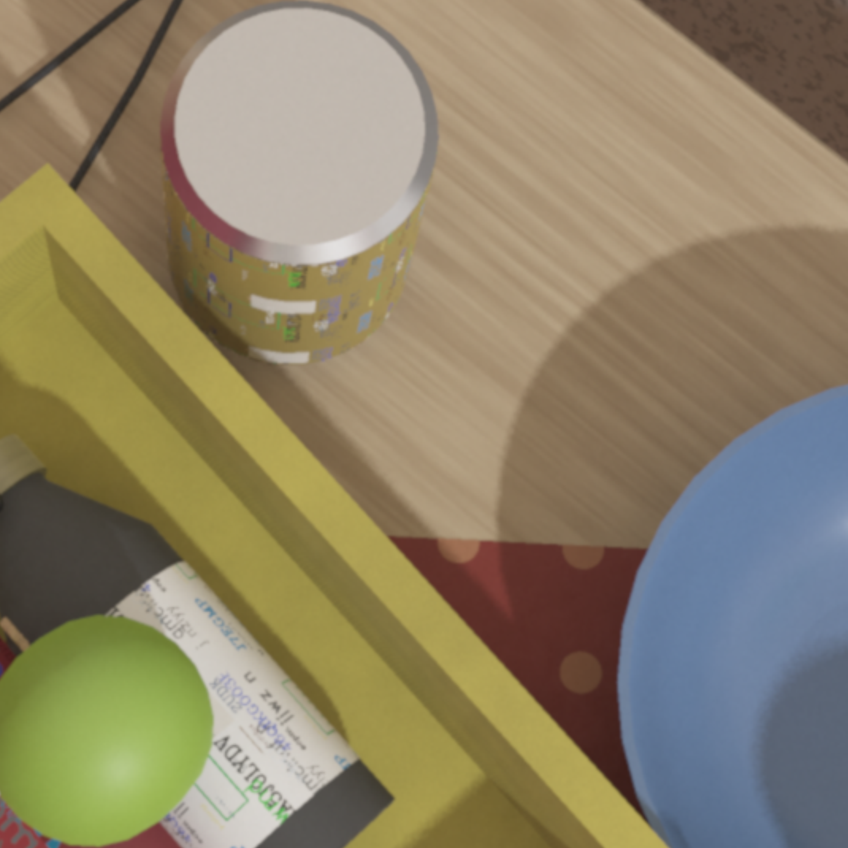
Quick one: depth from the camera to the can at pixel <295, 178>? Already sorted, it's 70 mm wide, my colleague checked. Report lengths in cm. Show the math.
True size = 7.0 cm (your figure)
Edges: (164, 183), (430, 183)
Size in pixels = 430 - 164 = 266 px
Focal length ~ 2540 px
Distance from the camera = focal length * true size / size in pixels = 2540 * 7.0 / 266 = 66.8 cm
